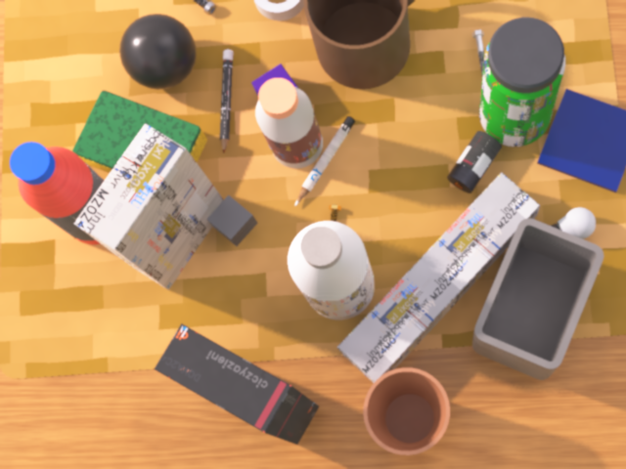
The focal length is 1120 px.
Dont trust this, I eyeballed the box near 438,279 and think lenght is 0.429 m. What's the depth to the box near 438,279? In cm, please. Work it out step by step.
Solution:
Physical span ≈ 20.4 cm
Edge pixels: (357, 367), (523, 191)
Span in pixels = sqrt((523 - 357)^2 + (367 - 191)^2) = 242 px
Depth = focal length * physical span / span in pixels = 1120 * 20.4 / 242 = 94.4 cm
